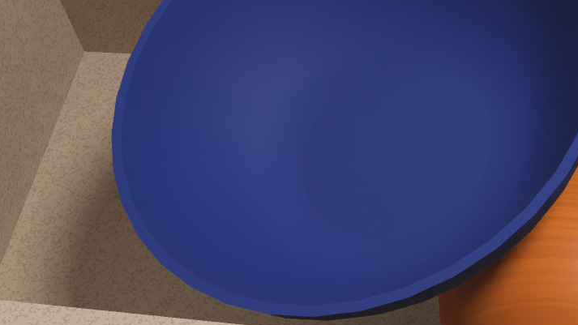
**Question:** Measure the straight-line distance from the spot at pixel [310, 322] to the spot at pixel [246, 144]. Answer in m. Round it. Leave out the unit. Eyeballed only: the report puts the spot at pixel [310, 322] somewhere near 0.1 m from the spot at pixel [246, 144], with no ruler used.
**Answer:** 0.08

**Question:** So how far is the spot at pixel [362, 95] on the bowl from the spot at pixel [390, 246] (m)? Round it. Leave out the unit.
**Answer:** 0.05

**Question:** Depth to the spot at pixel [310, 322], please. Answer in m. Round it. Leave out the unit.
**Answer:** 0.53

